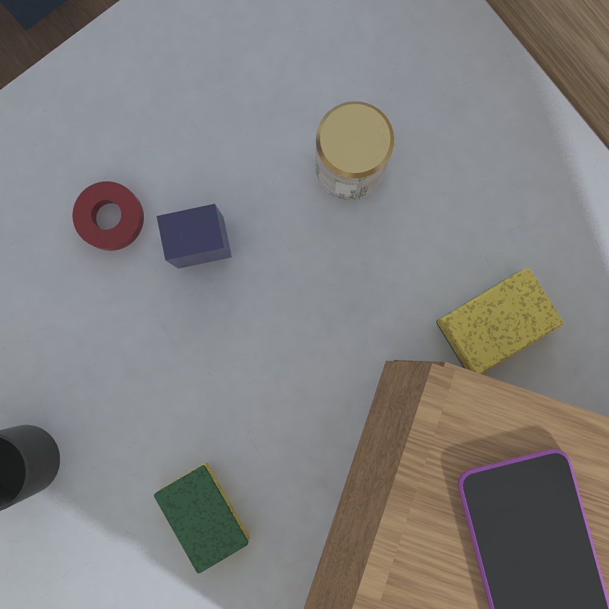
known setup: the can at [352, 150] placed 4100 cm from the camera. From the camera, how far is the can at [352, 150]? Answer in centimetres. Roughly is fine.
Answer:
It looks closer to 71 cm, so I'd double-check that 4100 cm.
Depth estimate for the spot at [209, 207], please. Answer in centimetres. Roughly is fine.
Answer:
75 cm
